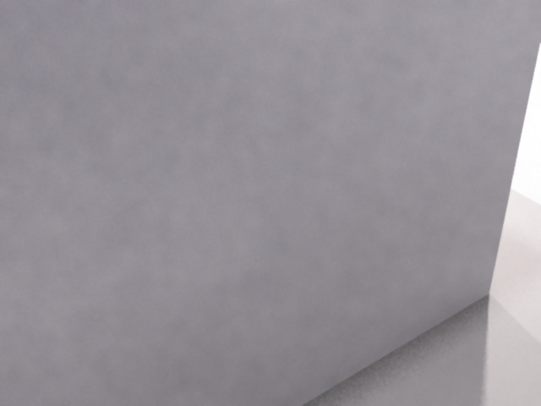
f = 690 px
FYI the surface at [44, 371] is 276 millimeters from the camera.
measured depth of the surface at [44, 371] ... 276 millimeters
